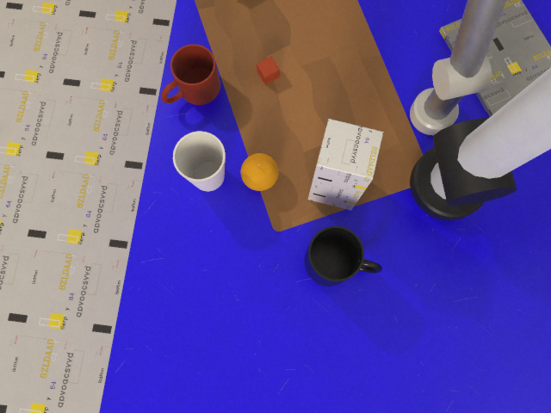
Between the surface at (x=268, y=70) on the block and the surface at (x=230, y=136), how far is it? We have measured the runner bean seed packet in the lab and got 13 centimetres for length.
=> Roughly 13.3 centimetres.
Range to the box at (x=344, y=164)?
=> Roughly 66.5 centimetres.
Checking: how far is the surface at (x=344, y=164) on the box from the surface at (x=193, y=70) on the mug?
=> Roughly 38.9 centimetres.
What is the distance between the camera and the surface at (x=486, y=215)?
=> Roughly 85.2 centimetres.
